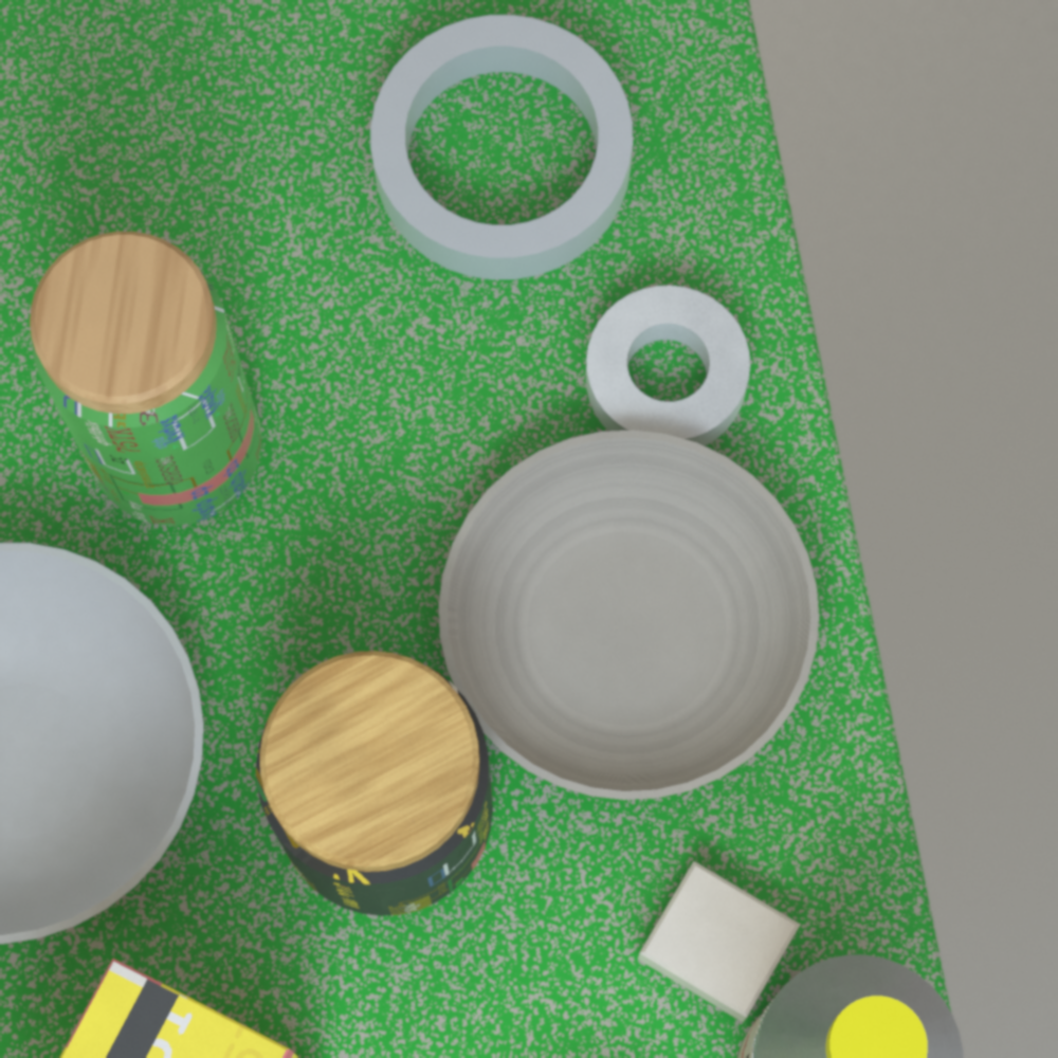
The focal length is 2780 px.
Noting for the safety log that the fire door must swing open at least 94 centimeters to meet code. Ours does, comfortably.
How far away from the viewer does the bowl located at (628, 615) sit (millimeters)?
1060
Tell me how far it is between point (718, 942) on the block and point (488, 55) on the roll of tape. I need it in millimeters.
362
